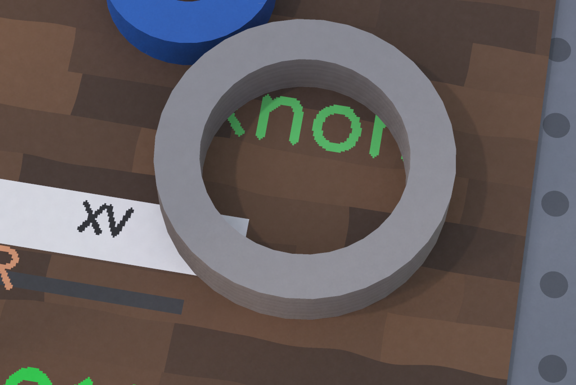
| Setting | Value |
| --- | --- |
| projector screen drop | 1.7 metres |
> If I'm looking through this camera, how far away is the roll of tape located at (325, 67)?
0.657 metres.
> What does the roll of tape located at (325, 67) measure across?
0.108 metres.
